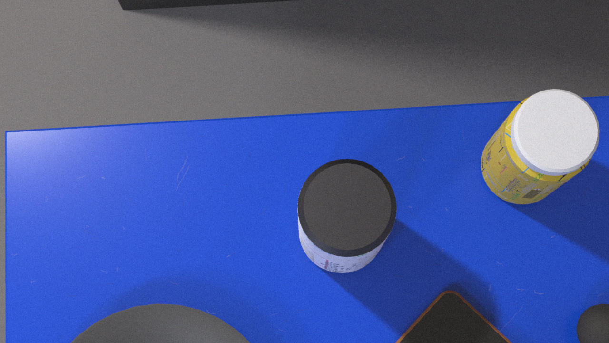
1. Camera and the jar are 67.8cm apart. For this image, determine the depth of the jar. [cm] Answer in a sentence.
That's 67.8cm.
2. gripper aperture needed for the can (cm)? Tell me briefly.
6.5cm wide.
